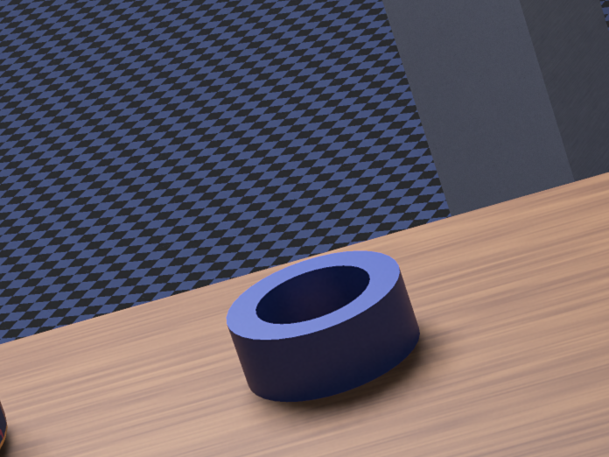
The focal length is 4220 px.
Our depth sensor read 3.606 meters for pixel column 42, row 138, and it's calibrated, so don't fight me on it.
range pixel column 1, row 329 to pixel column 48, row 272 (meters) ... 0.092
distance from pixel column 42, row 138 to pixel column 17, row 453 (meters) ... 2.756
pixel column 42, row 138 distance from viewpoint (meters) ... 3.606
